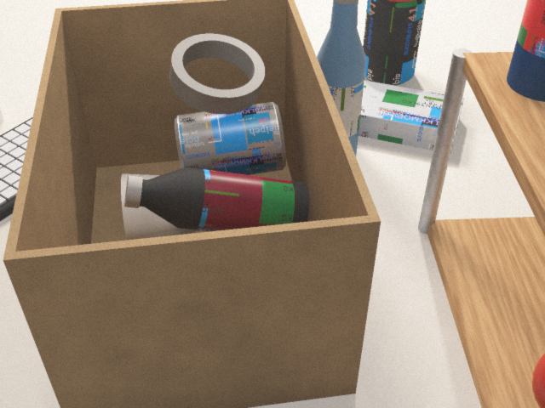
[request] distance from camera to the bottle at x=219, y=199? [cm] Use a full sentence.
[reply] In camera coordinates, the bottle at x=219, y=199 has a depth of 62.9 centimeters.
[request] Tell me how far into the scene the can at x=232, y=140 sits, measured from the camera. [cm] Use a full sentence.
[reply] Along the camera's viewing axis, the can at x=232, y=140 is 68.6 centimeters out.
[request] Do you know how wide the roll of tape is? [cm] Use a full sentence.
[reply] For the roll of tape, the width is 9.6 centimeters.
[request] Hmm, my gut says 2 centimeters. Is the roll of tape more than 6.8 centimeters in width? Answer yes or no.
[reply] Yes.
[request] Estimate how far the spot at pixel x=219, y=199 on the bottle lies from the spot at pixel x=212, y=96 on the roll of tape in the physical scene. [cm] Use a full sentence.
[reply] The direct distance between the spot at pixel x=212, y=96 on the roll of tape and the spot at pixel x=219, y=199 on the bottle works out to 11.1 centimeters.
